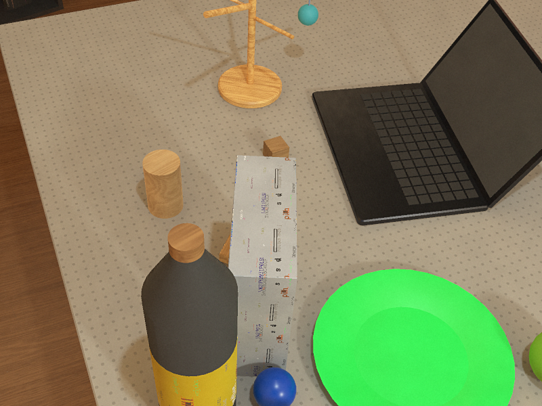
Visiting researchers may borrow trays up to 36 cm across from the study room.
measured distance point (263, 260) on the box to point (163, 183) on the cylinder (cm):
30
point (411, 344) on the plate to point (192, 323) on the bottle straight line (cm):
37
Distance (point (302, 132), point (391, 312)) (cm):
37
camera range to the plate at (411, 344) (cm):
86
